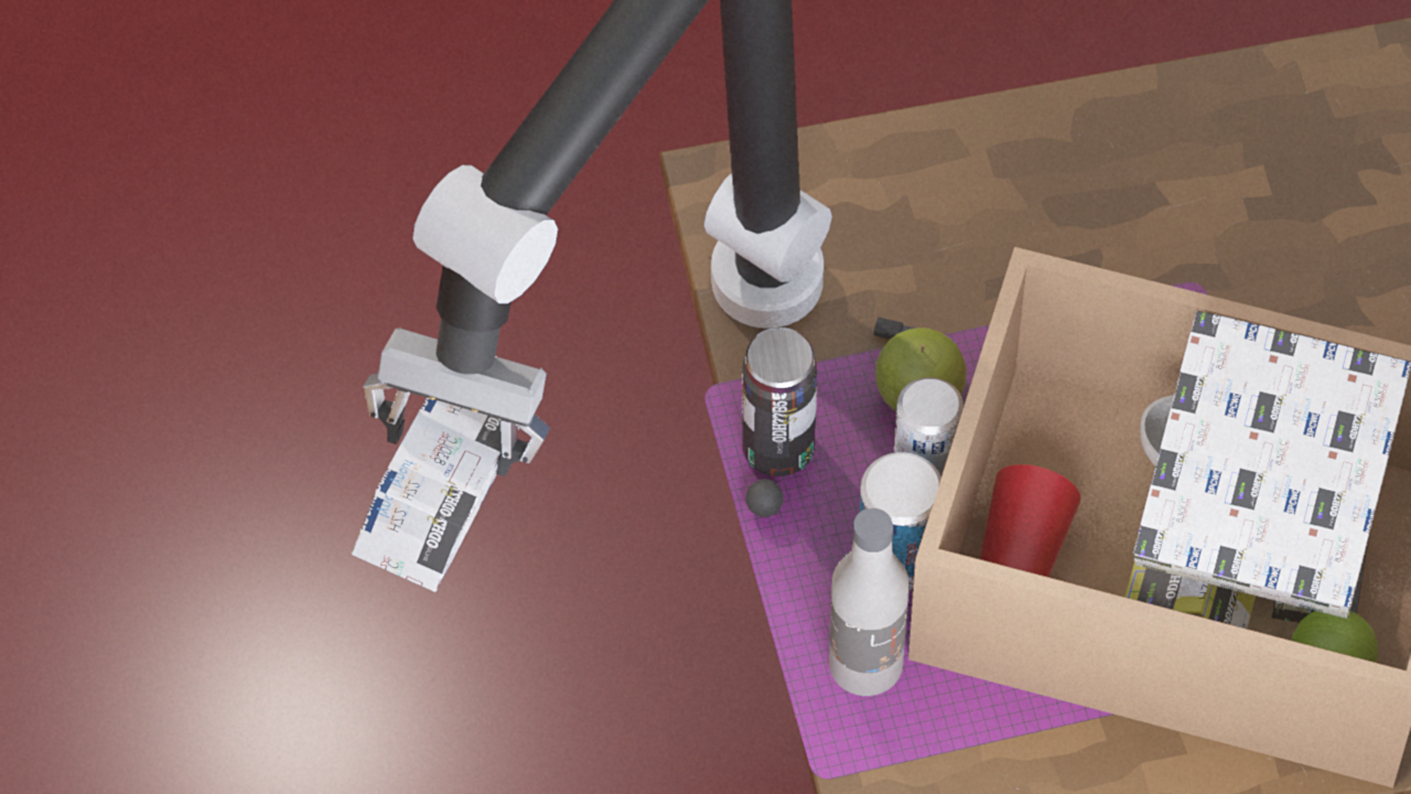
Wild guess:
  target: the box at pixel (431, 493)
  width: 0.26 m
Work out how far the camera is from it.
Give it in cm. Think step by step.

Actual size ≈ 7.3 cm
Edges: (389, 467), (475, 512)
Size in pixels = sqrt((475 - 389)^2 + (512 - 467)^2) = 97 px
Focal length ≈ 4530 px
Distance from the camera = focal length * actual size / size in pixels = 4530 * 7.3 / 97 = 340.9 cm
